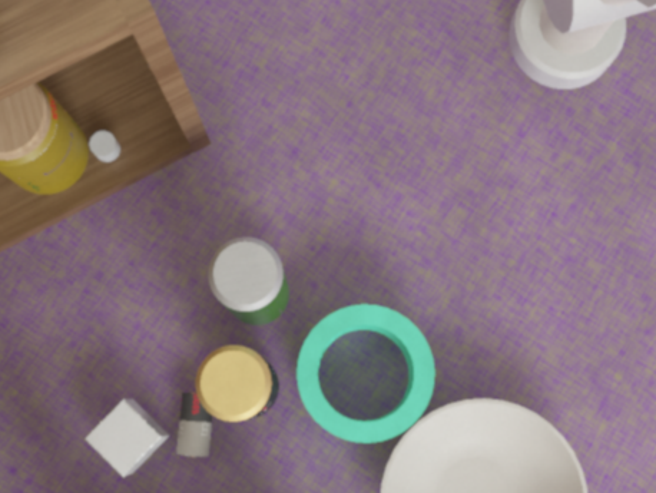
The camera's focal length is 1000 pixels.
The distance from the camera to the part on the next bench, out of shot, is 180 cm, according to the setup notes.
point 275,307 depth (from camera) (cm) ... 76
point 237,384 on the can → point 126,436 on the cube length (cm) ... 13.6
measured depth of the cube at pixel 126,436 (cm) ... 77.8
